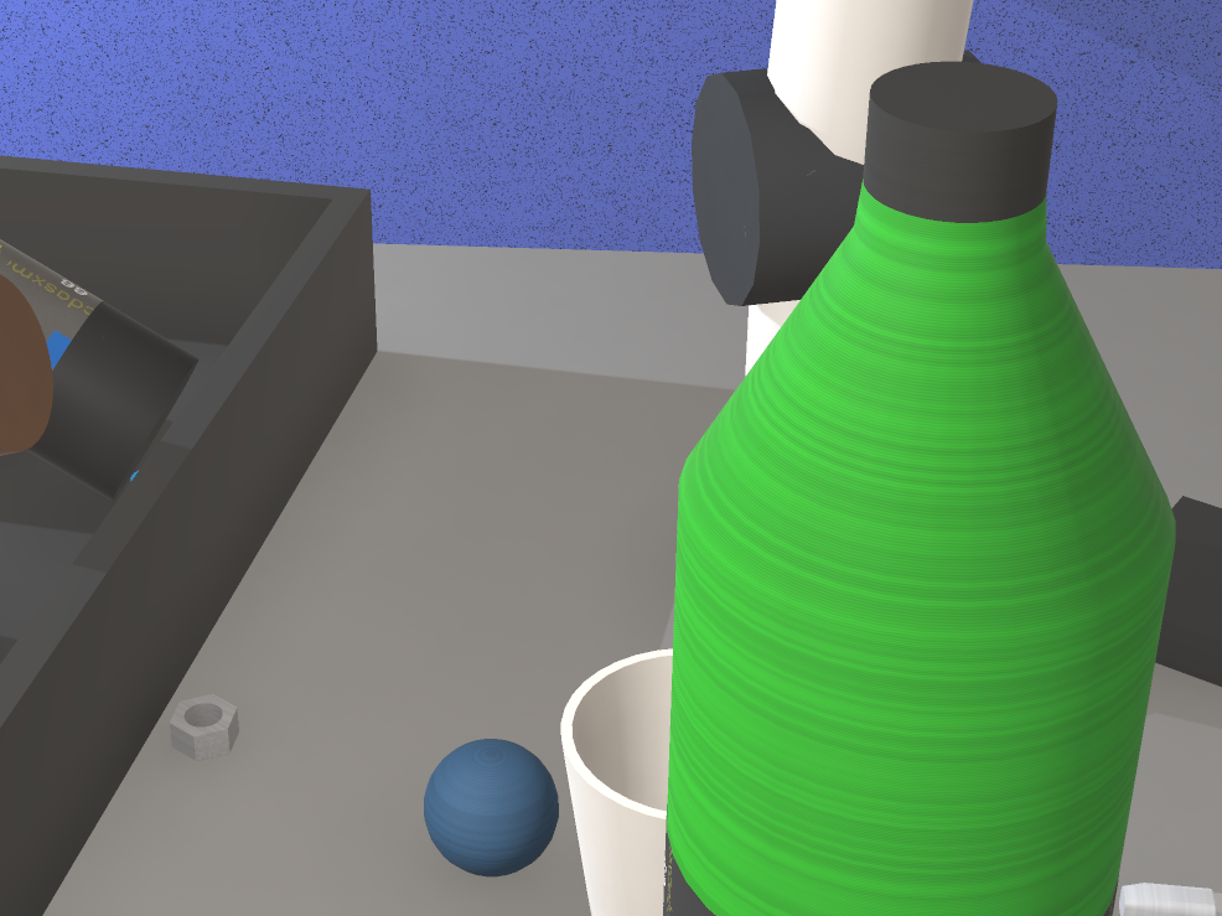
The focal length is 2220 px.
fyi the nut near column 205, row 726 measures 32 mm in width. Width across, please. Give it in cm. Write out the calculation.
True span = 3.2 cm (from the question)
There's nothing to calculate: the width is 3.2 cm.
